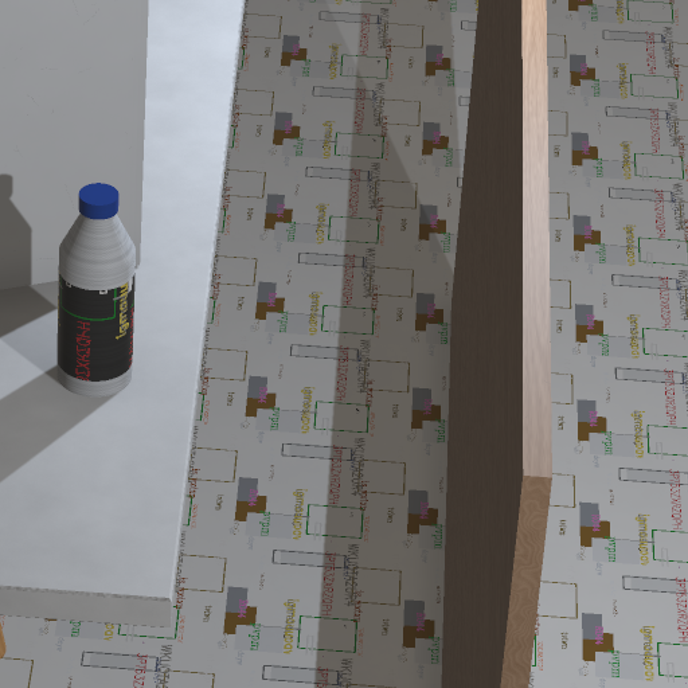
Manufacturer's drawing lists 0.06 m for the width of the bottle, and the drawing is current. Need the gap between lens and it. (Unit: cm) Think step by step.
Real size = 6.0 cm (as stated)
Edge pixels: (58, 288), (133, 290)
Size in the image = sqrt((133 - 58)**2 + (290 - 288)**2) = 75 px
Focal length ~ 3720 px
Distance from the camera = focal length * real size / size in the image = 3720 * 6.0 / 75 = 297.6 cm
